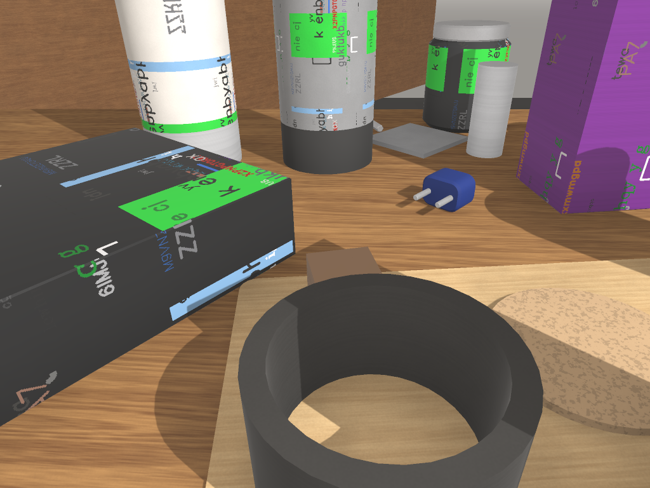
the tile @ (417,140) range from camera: 48 centimetres
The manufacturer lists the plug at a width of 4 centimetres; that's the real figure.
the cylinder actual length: 9 centimetres
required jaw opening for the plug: 4 centimetres
